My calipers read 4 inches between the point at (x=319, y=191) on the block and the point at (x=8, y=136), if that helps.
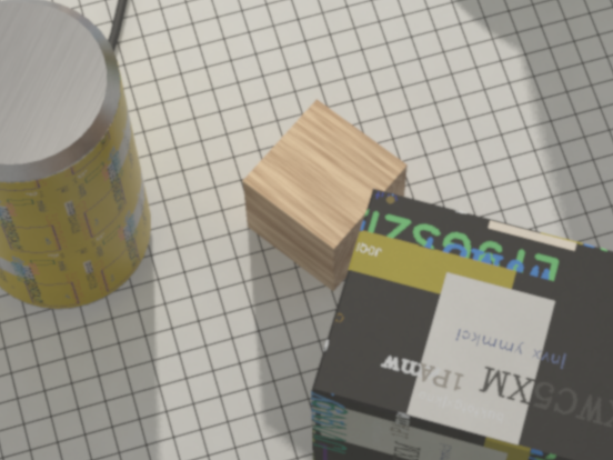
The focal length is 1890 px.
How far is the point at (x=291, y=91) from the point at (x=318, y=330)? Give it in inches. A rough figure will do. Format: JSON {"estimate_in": 3}
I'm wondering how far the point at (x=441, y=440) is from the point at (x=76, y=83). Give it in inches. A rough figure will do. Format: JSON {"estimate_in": 5}
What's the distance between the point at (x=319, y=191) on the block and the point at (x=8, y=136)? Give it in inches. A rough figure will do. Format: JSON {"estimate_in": 4}
